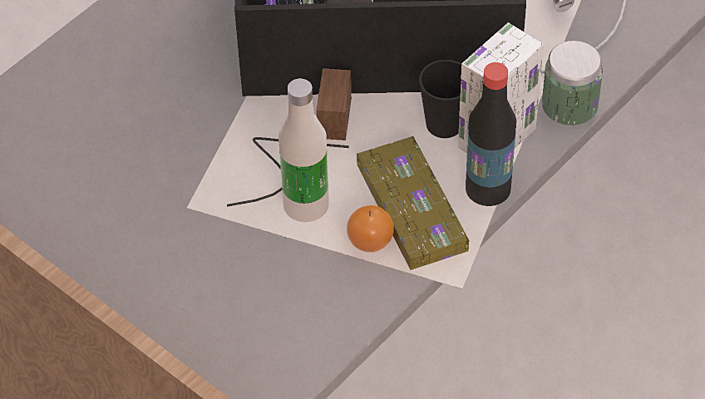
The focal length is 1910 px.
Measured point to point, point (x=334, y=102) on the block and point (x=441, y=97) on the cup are 0.15 m apart.
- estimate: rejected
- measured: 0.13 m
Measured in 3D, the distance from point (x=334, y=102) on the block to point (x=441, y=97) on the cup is 0.13 m.
